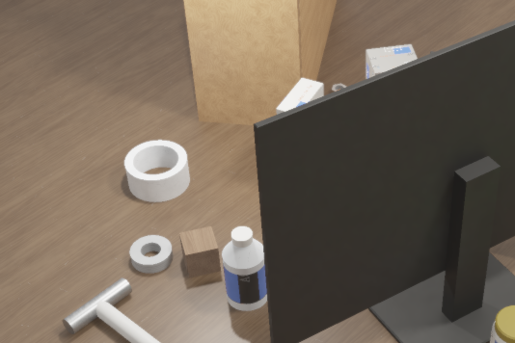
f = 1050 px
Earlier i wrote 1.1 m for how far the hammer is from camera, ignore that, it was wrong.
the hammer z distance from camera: 1.48 m
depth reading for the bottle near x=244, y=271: 1.49 m
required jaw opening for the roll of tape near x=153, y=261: 0.06 m
